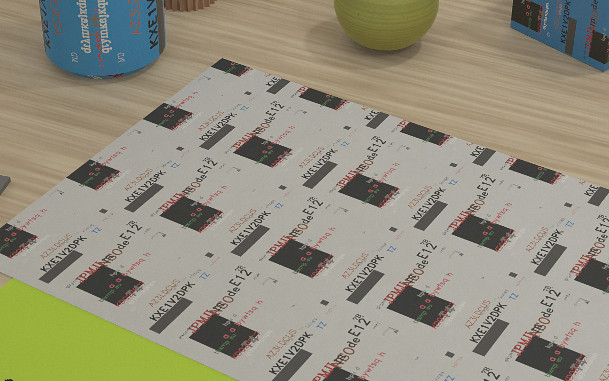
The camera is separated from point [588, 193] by 0.694 m.
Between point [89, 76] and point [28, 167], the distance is 0.085 m.
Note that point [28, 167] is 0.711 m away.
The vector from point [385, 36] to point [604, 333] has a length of 0.238 m.
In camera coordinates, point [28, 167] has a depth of 0.711 m.
